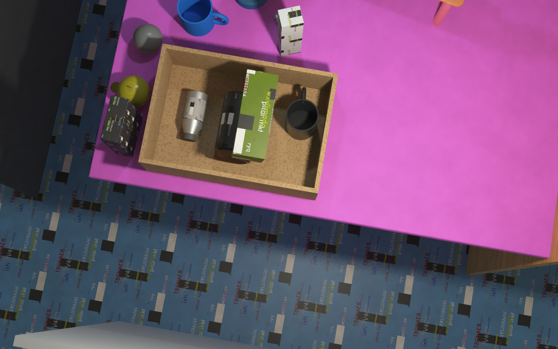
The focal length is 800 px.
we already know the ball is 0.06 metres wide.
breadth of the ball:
0.06 metres
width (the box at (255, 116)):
0.06 metres
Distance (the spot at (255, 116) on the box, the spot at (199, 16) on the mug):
0.33 metres
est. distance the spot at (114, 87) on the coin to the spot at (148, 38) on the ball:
0.13 metres
